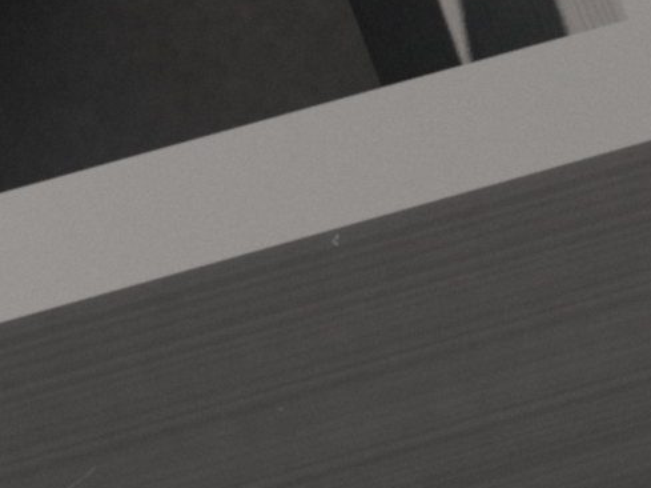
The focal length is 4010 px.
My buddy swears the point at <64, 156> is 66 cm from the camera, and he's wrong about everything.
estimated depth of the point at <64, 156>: 50 cm
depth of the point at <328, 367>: 38 cm
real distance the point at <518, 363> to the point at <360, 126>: 4 cm
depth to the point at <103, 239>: 36 cm
